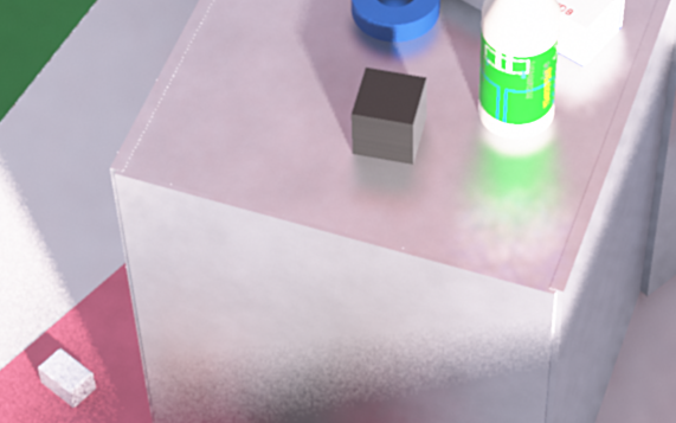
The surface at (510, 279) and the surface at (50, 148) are 74cm apart.
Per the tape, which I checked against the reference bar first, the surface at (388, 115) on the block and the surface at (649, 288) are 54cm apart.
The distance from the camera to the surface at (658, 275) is 209cm.
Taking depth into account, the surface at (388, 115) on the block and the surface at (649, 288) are 54cm apart.
